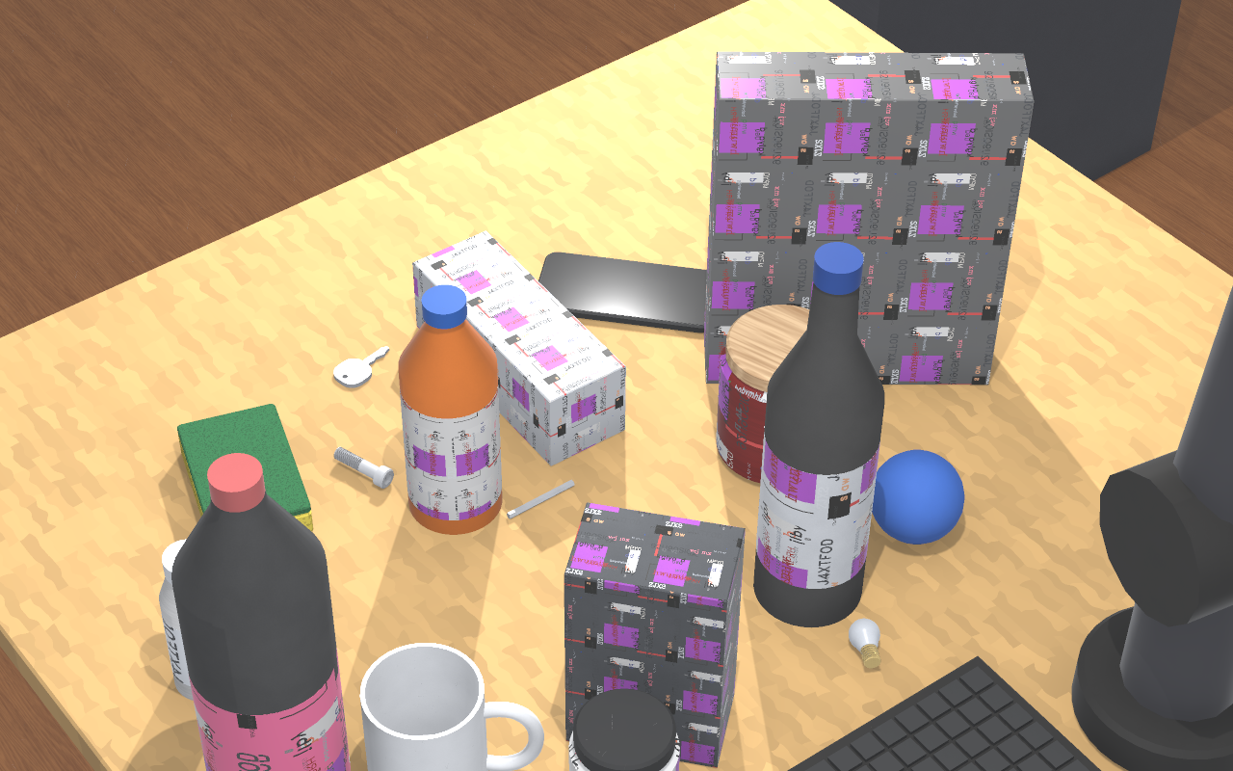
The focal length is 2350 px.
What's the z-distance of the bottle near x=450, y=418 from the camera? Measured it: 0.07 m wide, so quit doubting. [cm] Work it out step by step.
Real size = 7.0 cm (given)
Endpoints: (402, 413), (498, 406)
Apparent size = √((498 - 402)² + (413 - 406)²) = 96 px
Depth = focal length × real size / apparent size = 2350 × 7.0 / 96 = 171.4 cm
